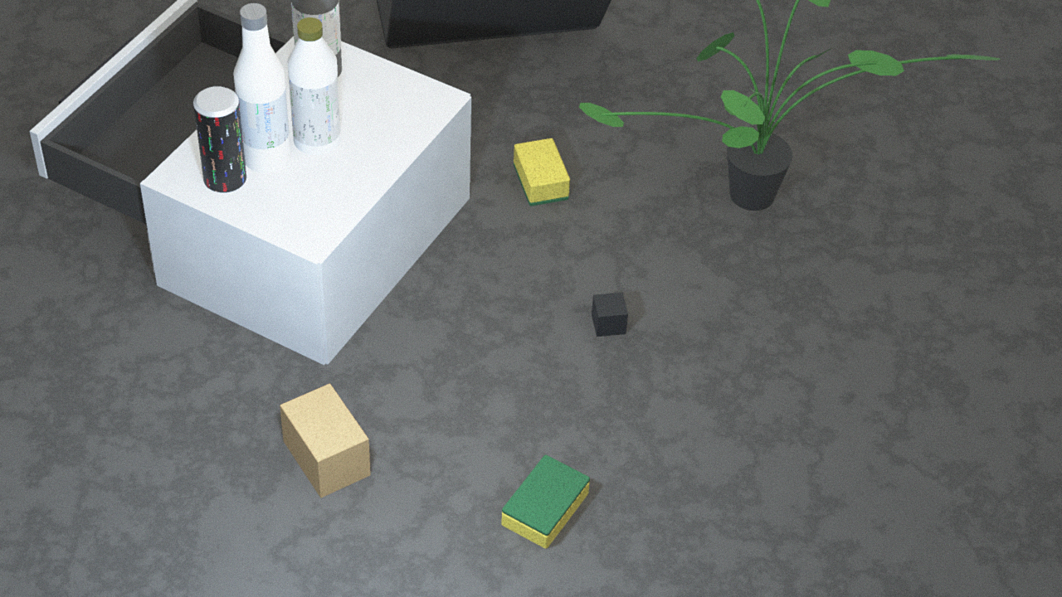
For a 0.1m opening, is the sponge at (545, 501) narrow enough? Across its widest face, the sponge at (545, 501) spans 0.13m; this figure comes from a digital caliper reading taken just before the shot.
No

